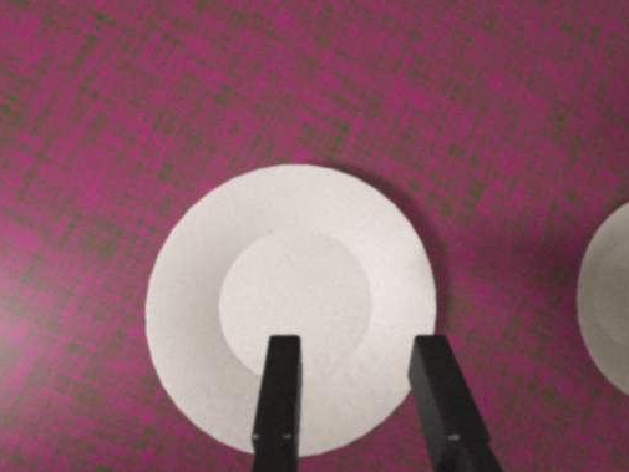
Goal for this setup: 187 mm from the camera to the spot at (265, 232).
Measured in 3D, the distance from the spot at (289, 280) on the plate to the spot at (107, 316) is 104 mm.
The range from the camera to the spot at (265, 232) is 196 mm.
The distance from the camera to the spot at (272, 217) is 194 mm.
